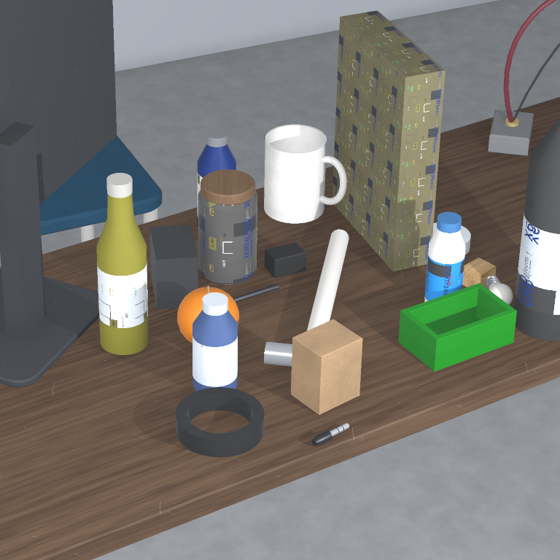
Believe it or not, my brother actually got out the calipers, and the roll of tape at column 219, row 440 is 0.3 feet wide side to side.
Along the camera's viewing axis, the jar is 7 feet out.
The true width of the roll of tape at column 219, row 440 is 0.3 feet.
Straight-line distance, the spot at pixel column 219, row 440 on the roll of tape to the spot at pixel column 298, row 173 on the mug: 1.6 feet.
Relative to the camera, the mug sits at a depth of 7.4 feet.
